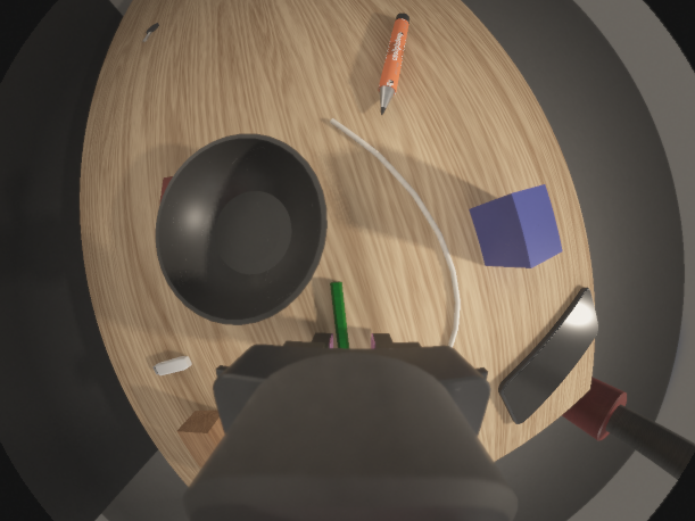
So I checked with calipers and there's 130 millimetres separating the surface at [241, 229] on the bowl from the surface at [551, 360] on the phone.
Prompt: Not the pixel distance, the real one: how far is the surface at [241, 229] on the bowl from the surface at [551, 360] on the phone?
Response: 130 millimetres, going by the figure you gave.

